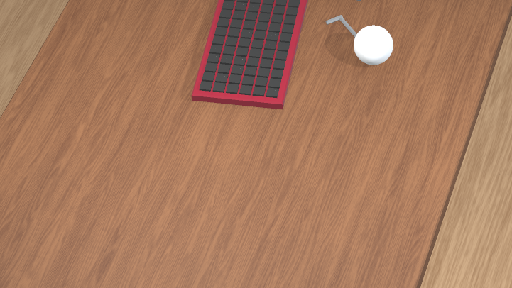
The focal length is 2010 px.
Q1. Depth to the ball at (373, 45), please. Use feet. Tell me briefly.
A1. Looks like 9.3 feet.

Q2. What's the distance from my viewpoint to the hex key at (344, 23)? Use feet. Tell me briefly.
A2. 9.7 feet.

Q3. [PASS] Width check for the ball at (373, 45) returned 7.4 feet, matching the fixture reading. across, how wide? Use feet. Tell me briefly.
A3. 7.4 feet can't be right. It looks like about 0.2 feet.

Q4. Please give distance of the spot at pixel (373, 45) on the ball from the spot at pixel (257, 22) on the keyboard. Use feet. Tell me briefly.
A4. Around 0.6 feet.

